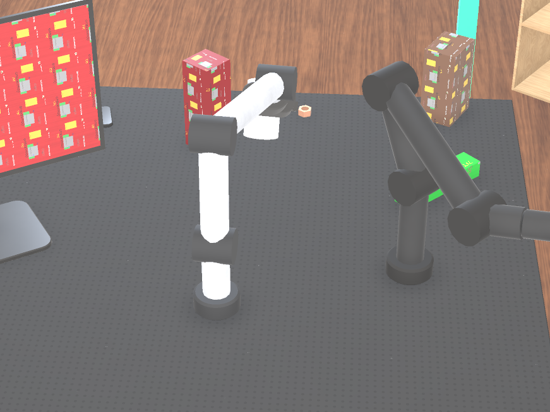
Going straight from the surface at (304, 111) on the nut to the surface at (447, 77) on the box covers 0.3 m.
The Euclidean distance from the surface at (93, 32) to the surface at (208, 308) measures 0.5 m.
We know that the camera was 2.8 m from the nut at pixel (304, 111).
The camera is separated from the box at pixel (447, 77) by 2.7 m.
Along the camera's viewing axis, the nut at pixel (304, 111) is 2.8 m out.
